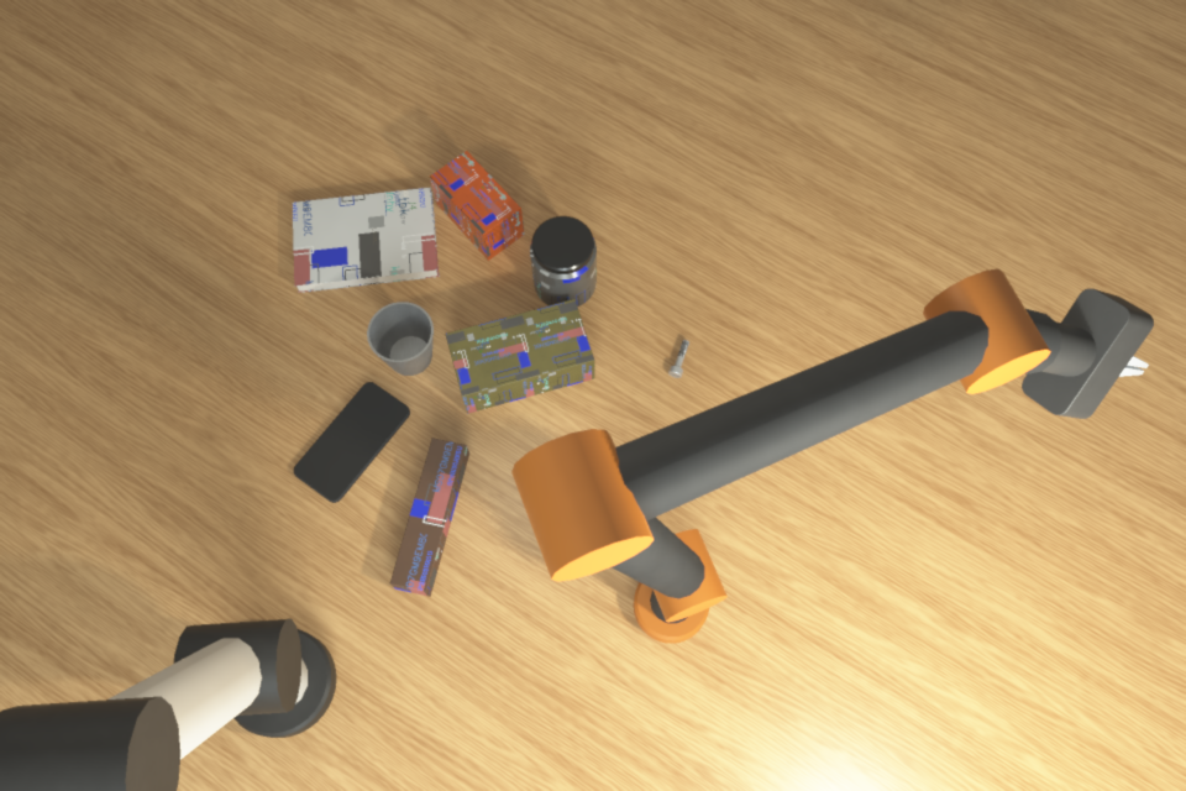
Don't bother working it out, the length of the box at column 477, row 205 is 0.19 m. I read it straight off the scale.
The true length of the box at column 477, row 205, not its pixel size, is 0.19 m.
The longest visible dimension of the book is 0.27 m.
